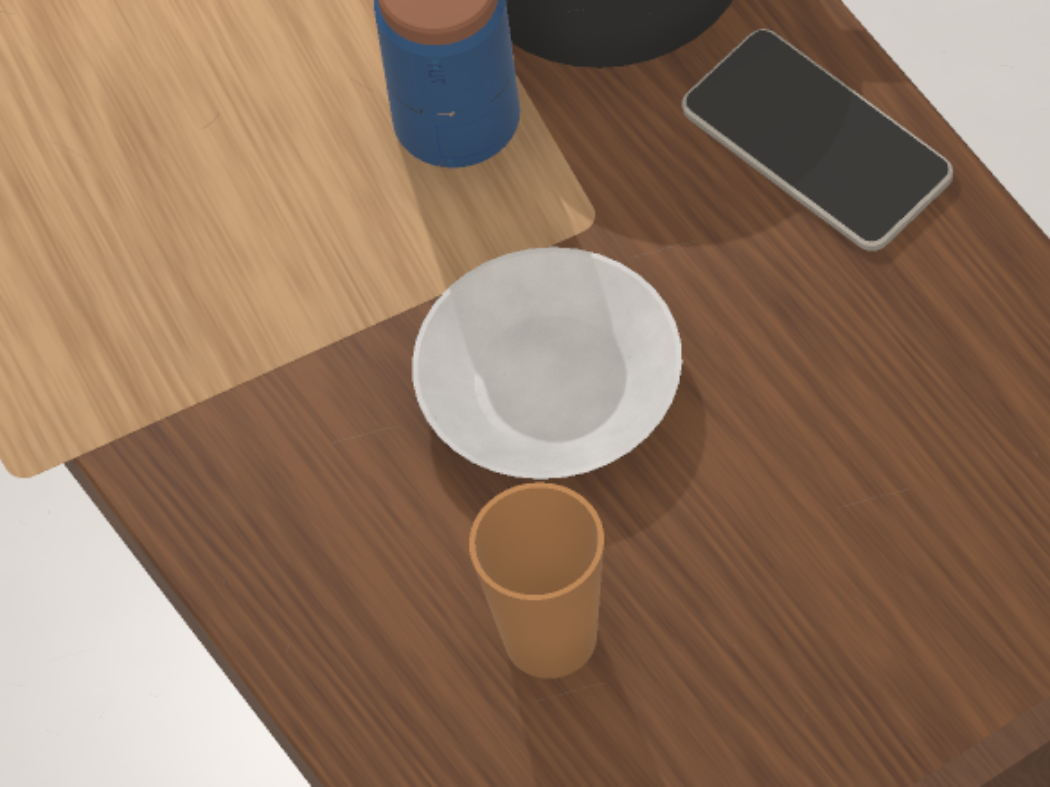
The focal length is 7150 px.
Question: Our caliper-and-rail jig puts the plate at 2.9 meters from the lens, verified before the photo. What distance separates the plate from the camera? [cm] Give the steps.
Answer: Depth ≈ 290.0 cm (given)
So the depth is 290.0 cm.
